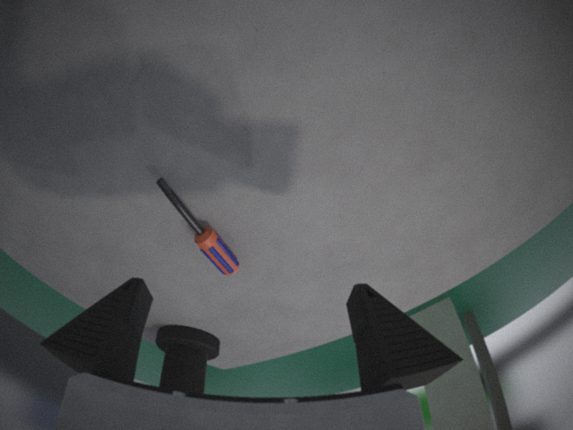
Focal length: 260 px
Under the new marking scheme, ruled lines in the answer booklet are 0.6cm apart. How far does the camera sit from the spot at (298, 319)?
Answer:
27.9cm
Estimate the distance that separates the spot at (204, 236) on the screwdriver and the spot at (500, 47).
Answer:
23.3cm
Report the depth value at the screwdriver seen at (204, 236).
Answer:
16.7cm
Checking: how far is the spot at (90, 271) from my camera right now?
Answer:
21.2cm
